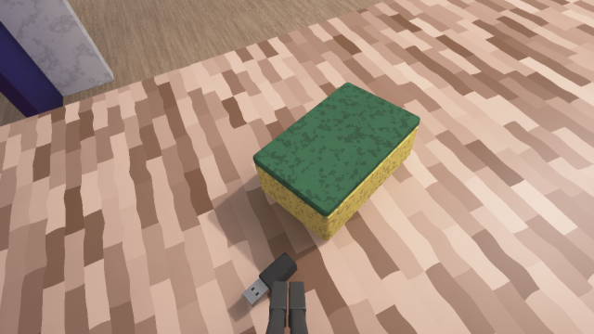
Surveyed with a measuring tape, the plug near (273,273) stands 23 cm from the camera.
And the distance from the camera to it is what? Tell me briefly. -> The depth is 23 cm.
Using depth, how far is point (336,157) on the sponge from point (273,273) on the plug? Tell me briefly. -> I get 10 cm.
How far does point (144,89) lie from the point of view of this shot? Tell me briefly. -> 40 cm.
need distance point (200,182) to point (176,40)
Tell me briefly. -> Straight line: 224 cm.
